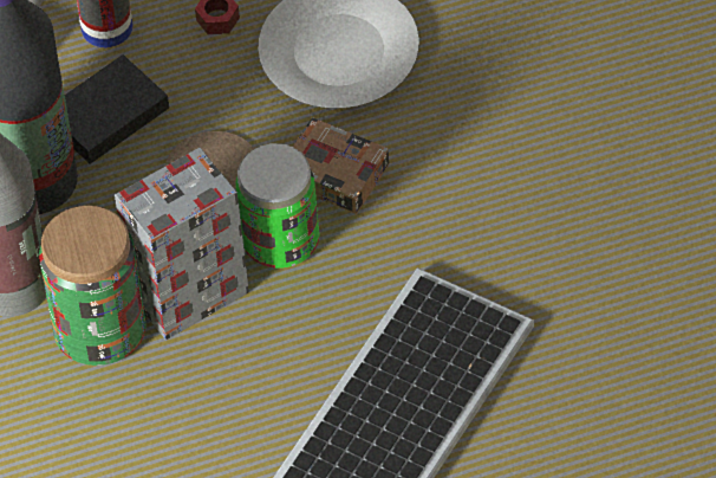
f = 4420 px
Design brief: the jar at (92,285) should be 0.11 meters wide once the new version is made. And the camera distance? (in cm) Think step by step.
True size: about 8.9 cm
Edges: (46, 293), (139, 276)
Size in the image = sqrt((139 - 46)^2 + (293 - 276)^2) = 95 px
Distance = focal length * true size / size in the image = 4420 * 8.9 / 95 = 414.1 cm
